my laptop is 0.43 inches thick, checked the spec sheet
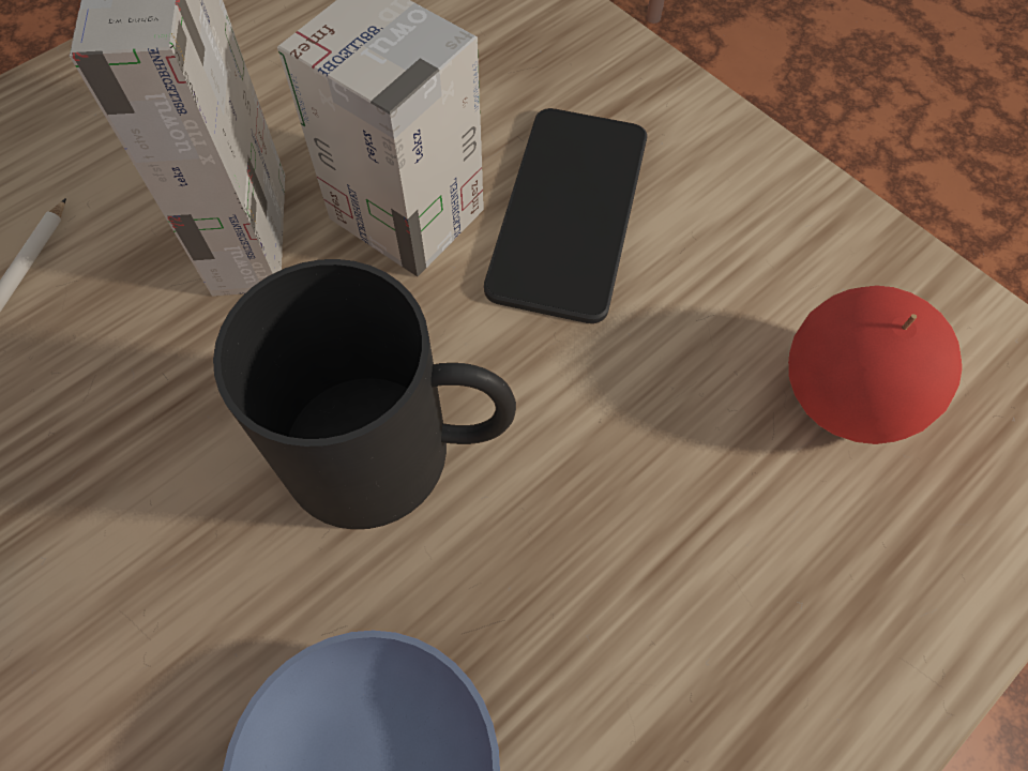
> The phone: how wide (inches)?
~2.9 inches
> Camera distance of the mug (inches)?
~17.3 inches
